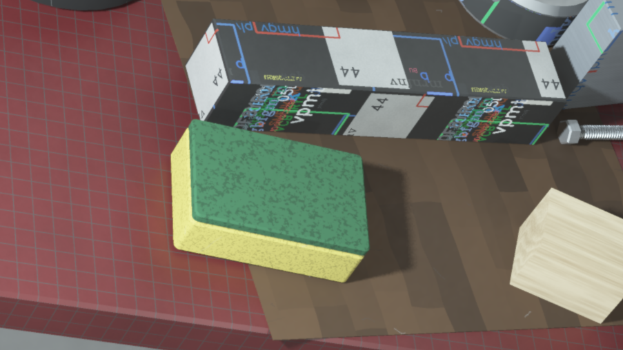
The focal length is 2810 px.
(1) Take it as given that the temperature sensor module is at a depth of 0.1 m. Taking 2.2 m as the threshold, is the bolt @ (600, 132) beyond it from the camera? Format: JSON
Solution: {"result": false}
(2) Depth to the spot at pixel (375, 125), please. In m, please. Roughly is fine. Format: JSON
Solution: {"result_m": 1.5}
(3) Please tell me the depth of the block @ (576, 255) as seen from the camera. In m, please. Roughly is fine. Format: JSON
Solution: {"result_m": 1.4}
